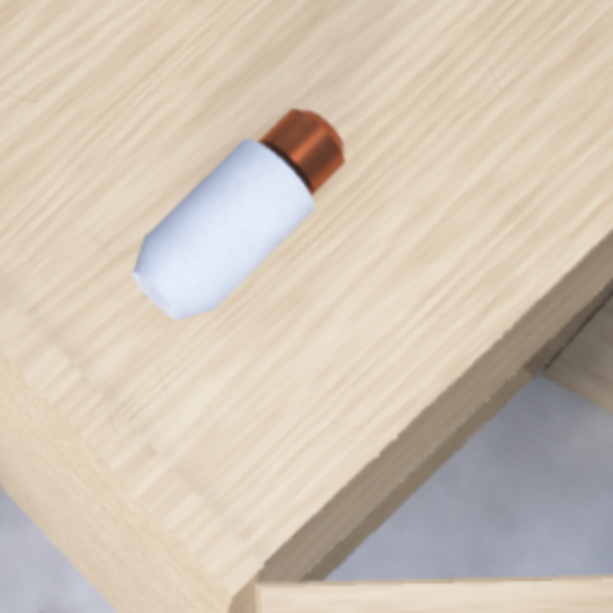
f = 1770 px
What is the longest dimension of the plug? approximately 0.051 m
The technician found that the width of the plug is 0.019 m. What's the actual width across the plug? 0.019 m
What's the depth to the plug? approximately 0.34 m
